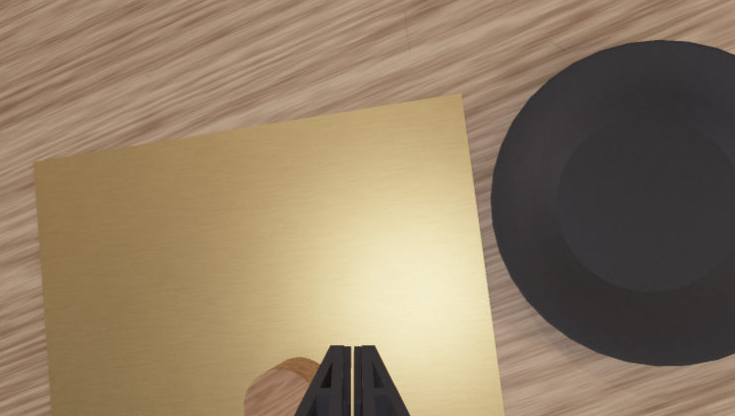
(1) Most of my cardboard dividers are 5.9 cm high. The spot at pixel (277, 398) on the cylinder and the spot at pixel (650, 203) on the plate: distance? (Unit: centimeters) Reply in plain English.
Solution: Estimated: 24.7 cm.
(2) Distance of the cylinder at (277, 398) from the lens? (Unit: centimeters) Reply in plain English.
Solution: Estimated at 35.4 cm.
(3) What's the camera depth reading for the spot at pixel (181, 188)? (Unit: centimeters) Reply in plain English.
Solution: That's 41.8 cm.
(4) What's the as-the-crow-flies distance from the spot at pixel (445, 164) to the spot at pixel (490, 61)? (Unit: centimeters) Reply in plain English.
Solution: My estimate is 7.1 cm.
